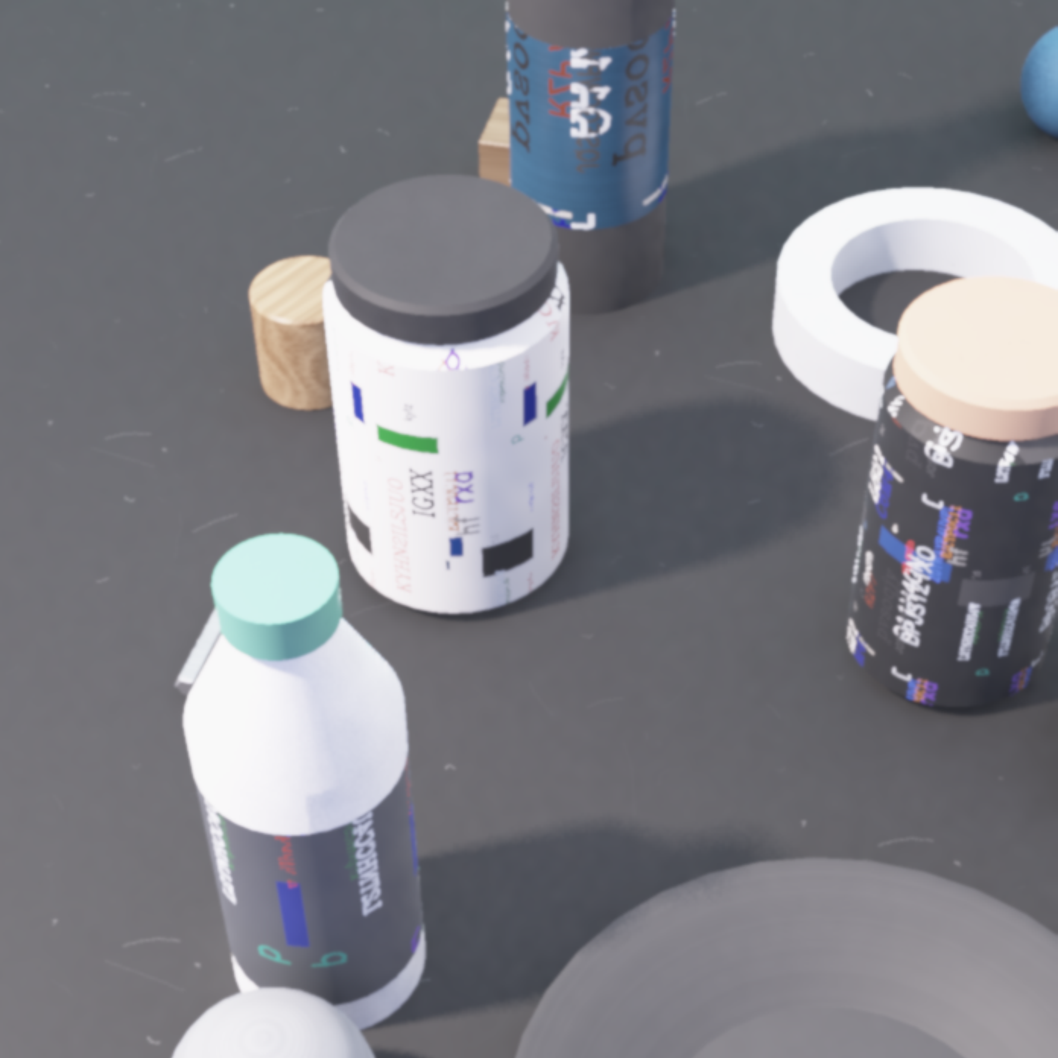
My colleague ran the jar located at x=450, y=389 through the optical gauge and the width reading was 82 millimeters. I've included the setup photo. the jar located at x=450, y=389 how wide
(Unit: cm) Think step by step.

Physical size ≈ 8.2 cm, as given
There's nothing to calculate: the width is 8.2 cm.
